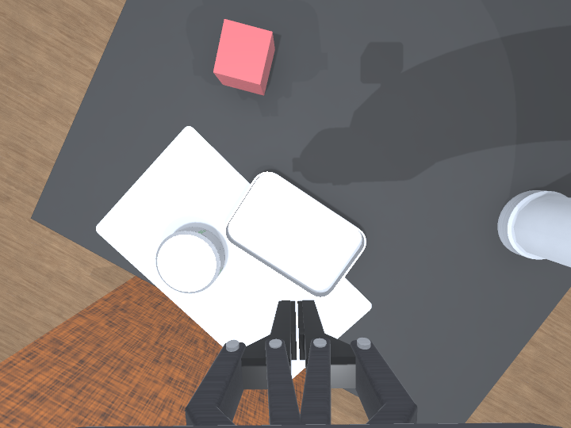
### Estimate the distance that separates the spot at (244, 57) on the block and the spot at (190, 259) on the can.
Approximately 25.1 cm.

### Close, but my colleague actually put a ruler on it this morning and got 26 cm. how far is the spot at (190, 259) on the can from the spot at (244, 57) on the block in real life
It's 26 cm.

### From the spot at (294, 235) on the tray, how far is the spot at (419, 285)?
It comes to 19.7 cm.

